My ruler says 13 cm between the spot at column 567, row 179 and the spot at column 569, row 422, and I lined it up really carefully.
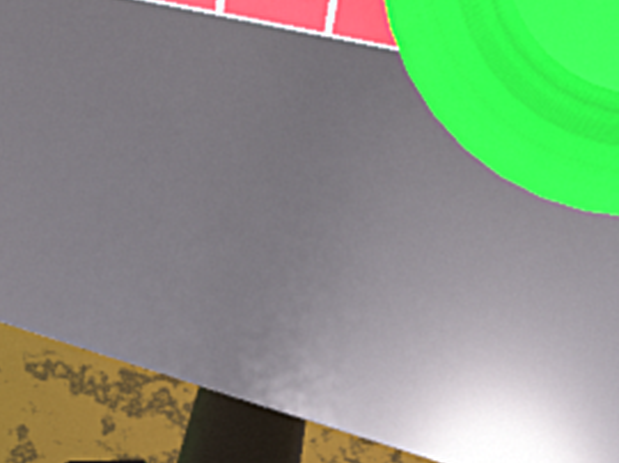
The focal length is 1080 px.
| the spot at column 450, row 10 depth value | 38.6 cm |
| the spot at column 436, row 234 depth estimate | 44 cm |
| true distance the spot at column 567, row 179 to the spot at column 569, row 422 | 13 cm |
